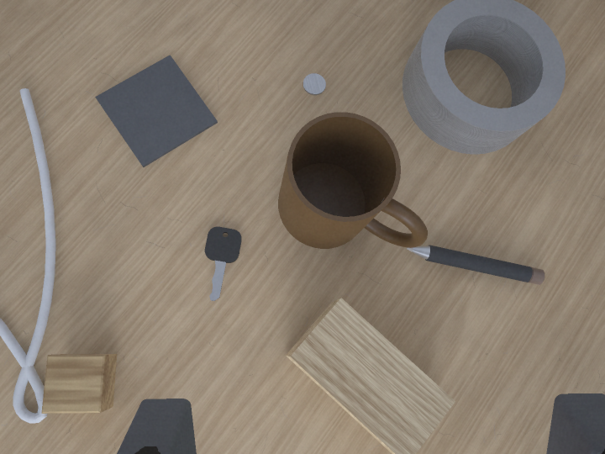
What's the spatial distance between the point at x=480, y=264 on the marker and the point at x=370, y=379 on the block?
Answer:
12.5 centimeters.
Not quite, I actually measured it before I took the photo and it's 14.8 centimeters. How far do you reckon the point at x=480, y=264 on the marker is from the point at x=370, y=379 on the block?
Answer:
14.8 centimeters.
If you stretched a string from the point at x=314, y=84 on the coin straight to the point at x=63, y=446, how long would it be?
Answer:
37.5 centimeters.
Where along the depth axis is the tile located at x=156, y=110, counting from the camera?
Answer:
48.1 centimeters.
